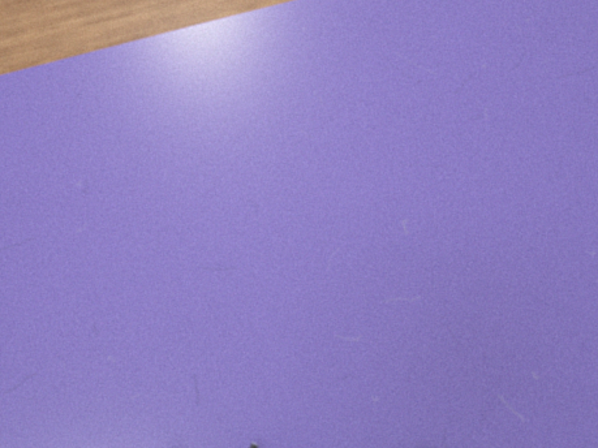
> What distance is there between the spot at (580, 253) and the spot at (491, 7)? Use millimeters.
117
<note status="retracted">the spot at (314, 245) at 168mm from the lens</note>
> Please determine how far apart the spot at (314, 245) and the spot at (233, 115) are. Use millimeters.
62
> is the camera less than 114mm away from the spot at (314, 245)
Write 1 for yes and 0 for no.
0
